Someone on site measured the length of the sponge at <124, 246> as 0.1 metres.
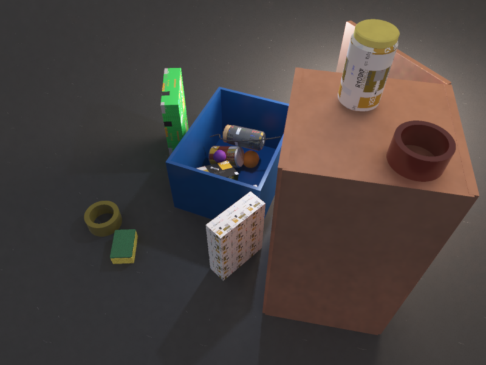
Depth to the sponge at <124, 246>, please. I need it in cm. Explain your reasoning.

Real size = 10.0 cm, as given
Edges: (121, 263), (126, 229)
Apparent size = sqrt((126 - 121)^2 + (263 - 229)^2) = 34 px
Focal length ≈ 410 px
Depth = focal length * real size / apparent size = 410 * 10.0 / 34 = 120.6 cm
